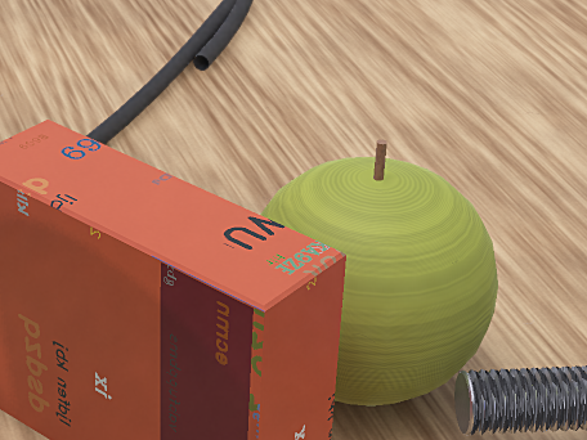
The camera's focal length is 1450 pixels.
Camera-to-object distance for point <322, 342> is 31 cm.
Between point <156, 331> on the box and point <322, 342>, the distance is 3.6 cm.
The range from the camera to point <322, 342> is 31 cm.
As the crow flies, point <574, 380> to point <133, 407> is 10.4 cm.
